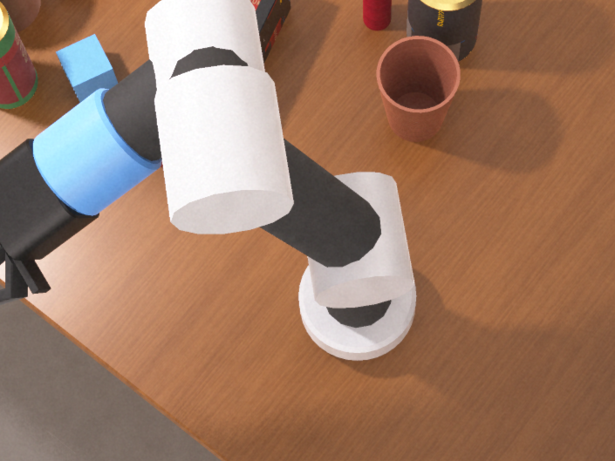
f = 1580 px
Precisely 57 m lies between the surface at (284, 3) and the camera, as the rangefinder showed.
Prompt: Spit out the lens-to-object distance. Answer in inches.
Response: I think there's been a mix-up: it looks like 57.2 inches, not 57 m.

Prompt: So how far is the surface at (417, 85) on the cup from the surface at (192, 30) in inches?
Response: 16.3 inches

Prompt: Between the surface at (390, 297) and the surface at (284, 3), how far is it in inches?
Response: 14 inches

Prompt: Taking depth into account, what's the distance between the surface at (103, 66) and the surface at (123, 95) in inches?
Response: 13.8 inches

